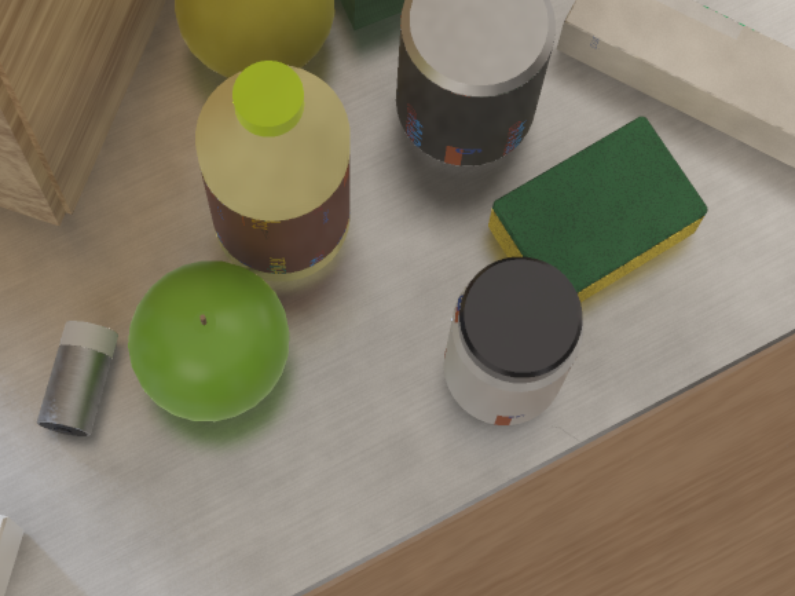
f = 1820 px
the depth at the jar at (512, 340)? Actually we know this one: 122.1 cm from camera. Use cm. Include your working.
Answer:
Distance: about 122.1 cm (from the question)
Answer: 122.1 cm
